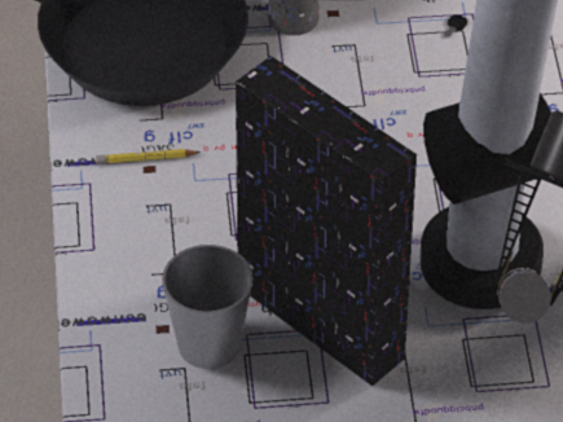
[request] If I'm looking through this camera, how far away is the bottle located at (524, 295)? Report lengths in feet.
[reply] 8 feet
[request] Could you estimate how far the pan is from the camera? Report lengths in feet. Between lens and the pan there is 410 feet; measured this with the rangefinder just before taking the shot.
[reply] Roughly 10 feet. The 410 feet figure must have the wrong number or unit.
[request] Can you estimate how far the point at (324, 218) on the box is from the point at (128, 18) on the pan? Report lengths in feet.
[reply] 2 feet
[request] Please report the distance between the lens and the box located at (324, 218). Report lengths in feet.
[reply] 9 feet
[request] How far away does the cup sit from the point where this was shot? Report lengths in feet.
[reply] 9 feet
